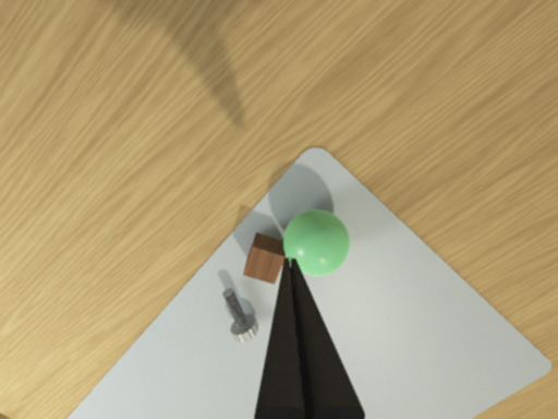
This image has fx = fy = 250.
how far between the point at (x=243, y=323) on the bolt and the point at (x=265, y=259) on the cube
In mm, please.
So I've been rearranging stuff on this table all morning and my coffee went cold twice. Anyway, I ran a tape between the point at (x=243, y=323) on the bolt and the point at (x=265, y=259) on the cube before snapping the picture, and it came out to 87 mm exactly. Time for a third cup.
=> 87 mm
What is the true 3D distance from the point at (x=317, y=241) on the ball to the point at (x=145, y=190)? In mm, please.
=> 166 mm
